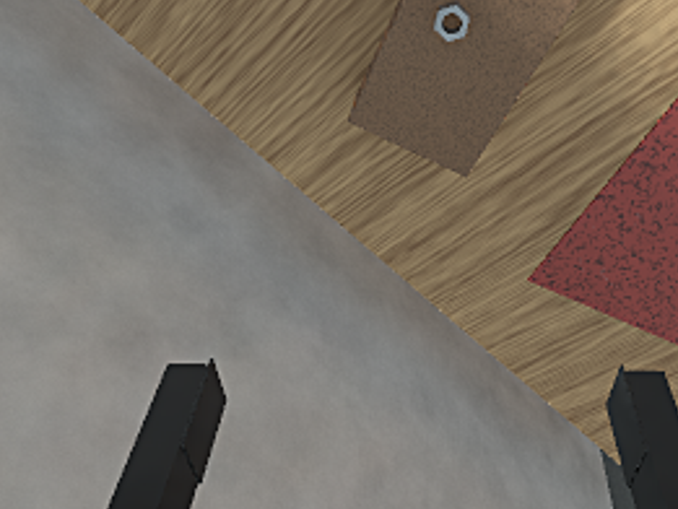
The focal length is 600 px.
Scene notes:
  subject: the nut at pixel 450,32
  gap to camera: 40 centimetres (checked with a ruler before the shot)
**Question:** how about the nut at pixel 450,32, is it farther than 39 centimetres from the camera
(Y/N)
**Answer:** Y

